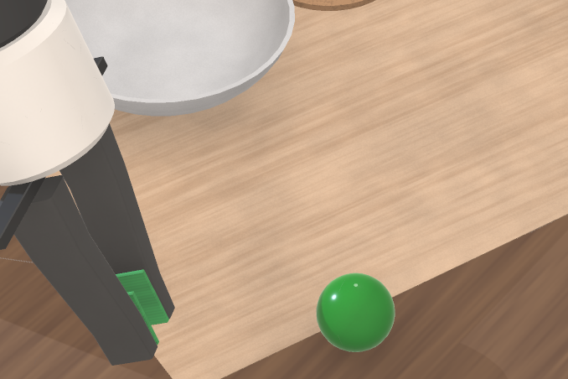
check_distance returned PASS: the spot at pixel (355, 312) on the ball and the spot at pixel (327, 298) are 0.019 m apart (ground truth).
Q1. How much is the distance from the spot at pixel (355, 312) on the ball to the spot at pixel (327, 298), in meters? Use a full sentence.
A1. The direct distance between the spot at pixel (355, 312) on the ball and the spot at pixel (327, 298) works out to 0.019 m.

